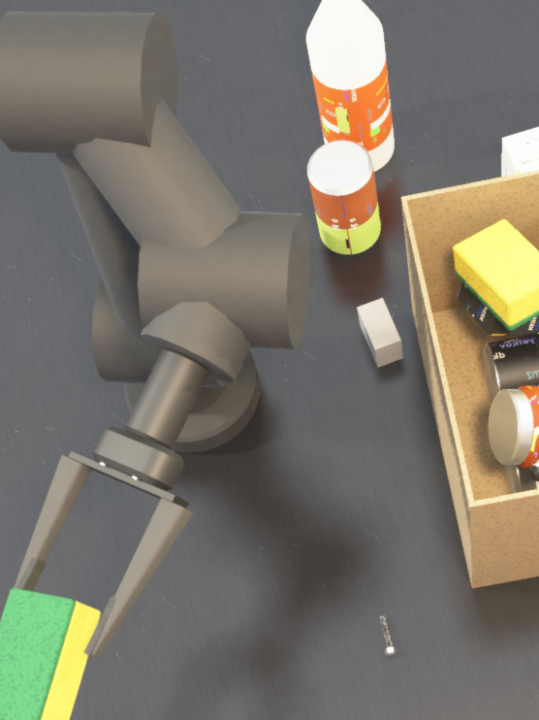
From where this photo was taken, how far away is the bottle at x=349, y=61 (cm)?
132.7
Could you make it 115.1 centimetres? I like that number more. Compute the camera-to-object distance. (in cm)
132.7
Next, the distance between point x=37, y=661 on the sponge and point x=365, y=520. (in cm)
43.6
